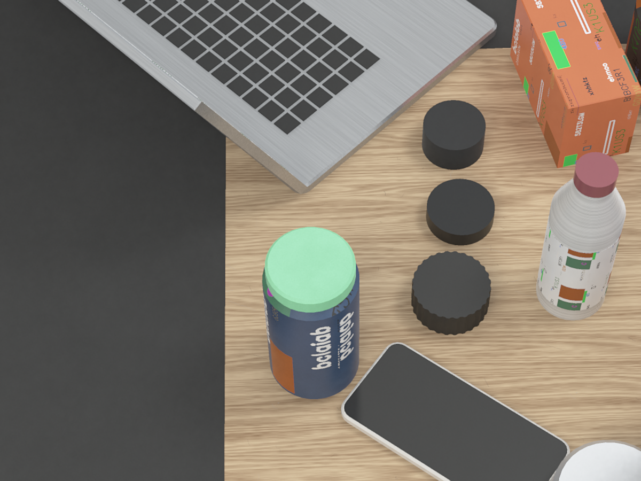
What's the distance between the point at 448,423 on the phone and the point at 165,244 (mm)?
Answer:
273 mm
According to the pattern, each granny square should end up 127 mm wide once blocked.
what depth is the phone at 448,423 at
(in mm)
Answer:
1173 mm
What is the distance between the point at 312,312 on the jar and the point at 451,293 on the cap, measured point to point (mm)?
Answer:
163 mm
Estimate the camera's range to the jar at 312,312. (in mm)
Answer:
1089 mm
